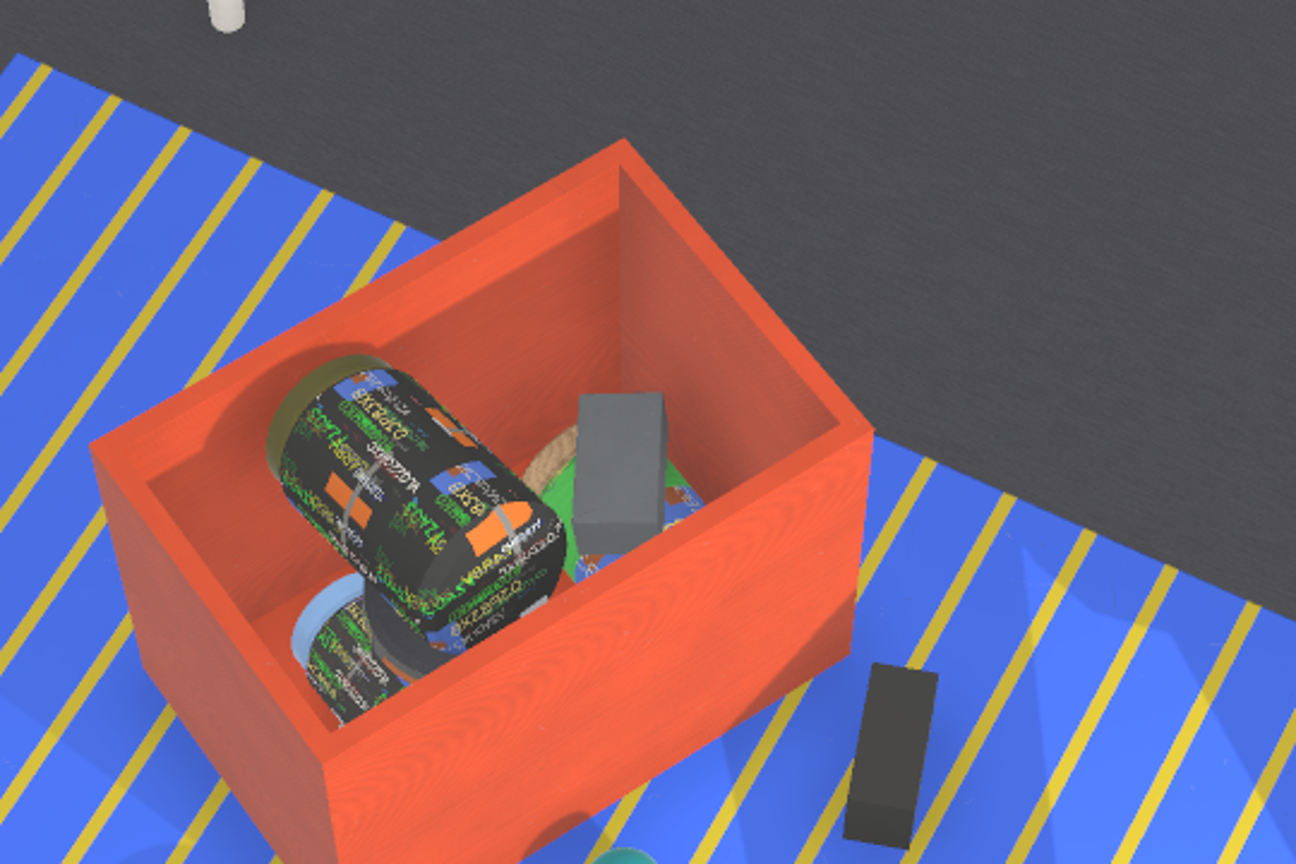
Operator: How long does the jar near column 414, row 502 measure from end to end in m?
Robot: 0.16 metres end to end.
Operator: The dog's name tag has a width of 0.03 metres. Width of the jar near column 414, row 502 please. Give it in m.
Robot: It measures about 0.08 metres.
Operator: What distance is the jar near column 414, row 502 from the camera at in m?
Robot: It's 1.67 metres away.
